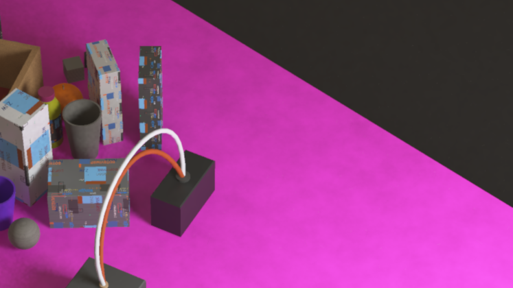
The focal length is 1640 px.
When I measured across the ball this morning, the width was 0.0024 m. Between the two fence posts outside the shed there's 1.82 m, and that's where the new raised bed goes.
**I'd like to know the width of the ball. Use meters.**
That 0.0024 m doesn't fit this picture. I'd estimate 0.06 m.

